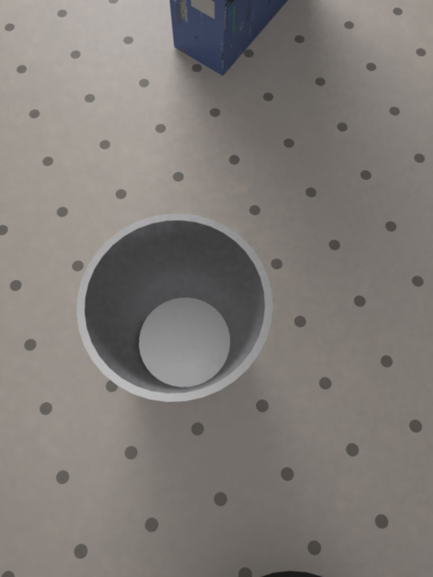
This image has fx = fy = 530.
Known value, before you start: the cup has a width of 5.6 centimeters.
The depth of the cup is 20.6 centimeters.
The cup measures 5.6 centimeters across.
